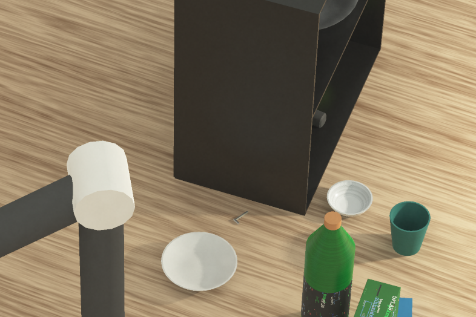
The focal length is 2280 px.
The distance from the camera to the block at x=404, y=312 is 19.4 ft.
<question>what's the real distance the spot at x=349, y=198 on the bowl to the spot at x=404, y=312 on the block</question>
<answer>1.4 ft</answer>
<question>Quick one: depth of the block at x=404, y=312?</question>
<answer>19.4 ft</answer>
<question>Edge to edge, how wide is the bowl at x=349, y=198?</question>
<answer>0.4 ft</answer>
